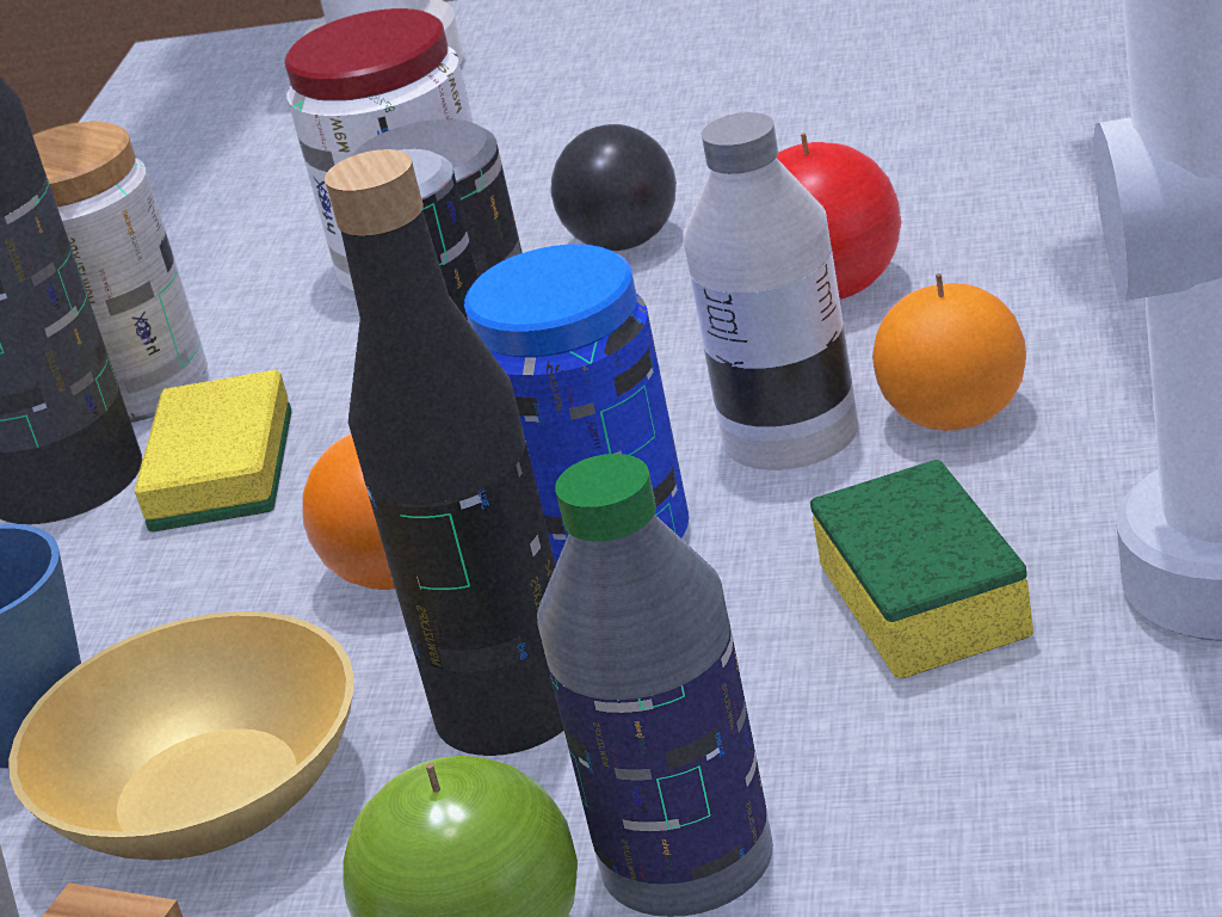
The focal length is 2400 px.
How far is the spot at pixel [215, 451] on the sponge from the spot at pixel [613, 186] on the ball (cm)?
24.7 cm.

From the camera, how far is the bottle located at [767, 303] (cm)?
99 cm.

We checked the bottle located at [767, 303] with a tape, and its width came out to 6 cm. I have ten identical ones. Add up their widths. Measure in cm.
60 cm.

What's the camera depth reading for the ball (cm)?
120 cm.

